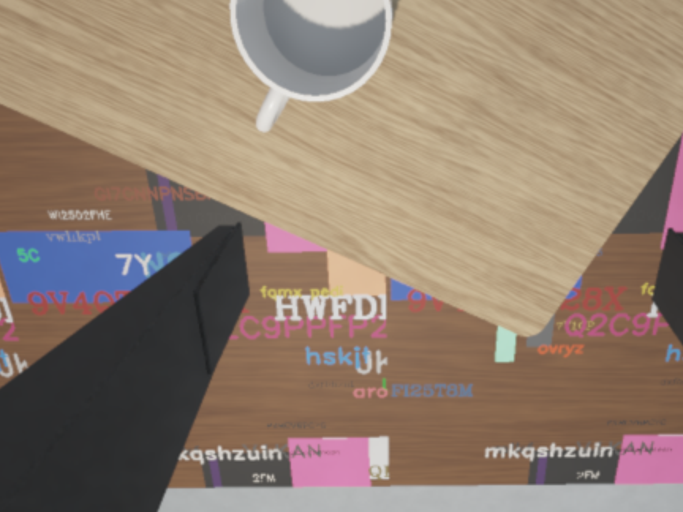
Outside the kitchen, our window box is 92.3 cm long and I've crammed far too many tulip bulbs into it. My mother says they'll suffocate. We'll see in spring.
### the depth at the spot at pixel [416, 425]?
Approximately 56.2 cm

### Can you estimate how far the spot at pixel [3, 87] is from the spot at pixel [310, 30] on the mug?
Approximately 22.7 cm

